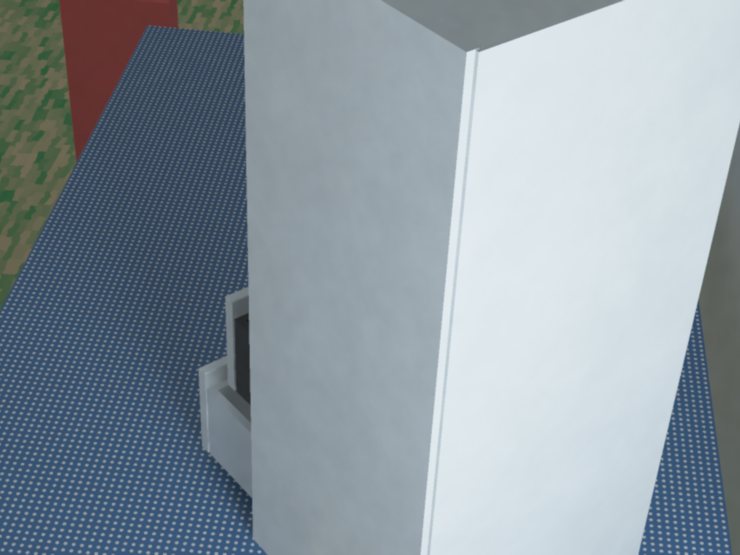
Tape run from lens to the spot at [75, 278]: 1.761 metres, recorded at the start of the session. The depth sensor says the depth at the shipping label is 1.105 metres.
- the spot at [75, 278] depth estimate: 1.761 metres
